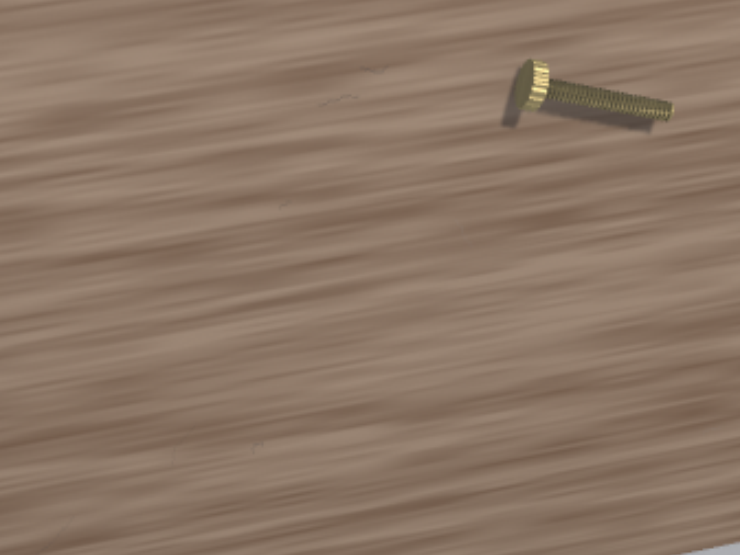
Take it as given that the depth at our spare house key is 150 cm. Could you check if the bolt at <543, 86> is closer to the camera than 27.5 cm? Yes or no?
Yes
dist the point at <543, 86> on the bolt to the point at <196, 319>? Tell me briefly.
Approximately 8.1 cm.
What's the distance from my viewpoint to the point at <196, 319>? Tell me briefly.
23.3 cm.
